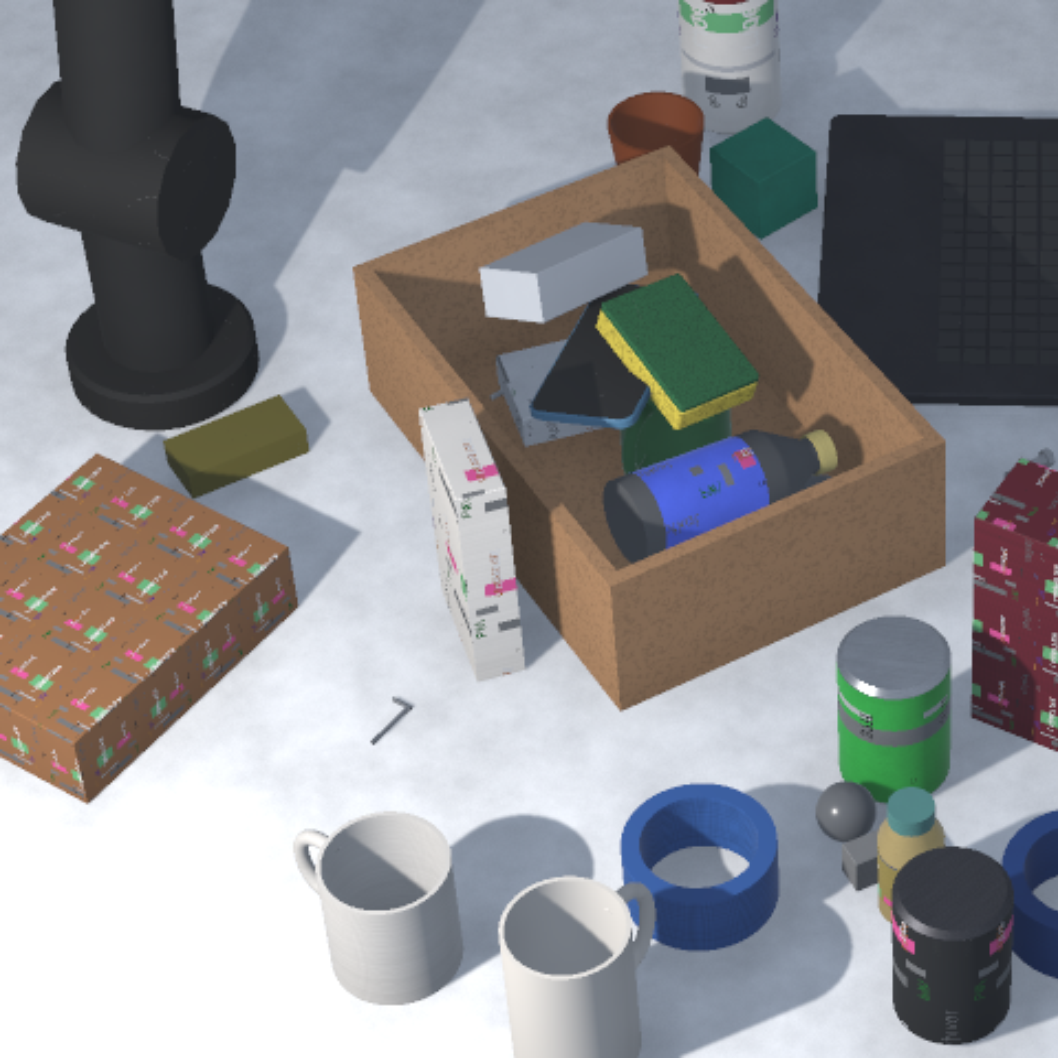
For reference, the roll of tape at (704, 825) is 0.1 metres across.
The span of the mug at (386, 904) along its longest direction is 0.12 metres.
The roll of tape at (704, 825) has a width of 0.1 metres.
